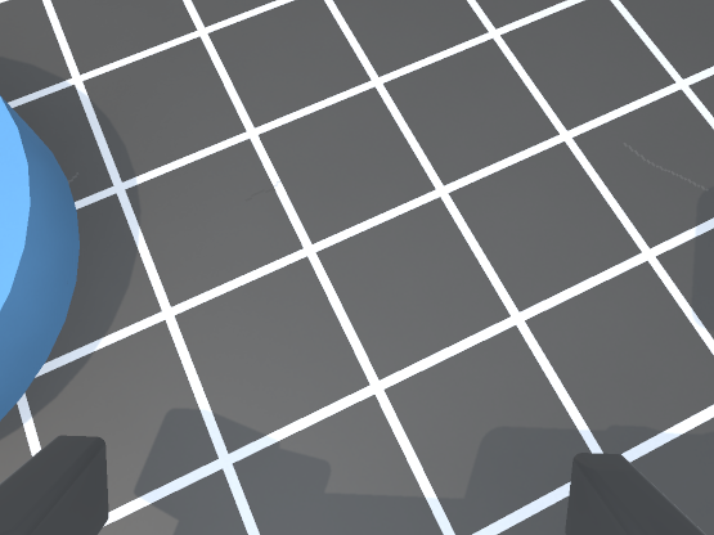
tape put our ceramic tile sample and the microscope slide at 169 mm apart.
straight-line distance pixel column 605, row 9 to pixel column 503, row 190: 68 mm
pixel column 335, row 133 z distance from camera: 157 mm
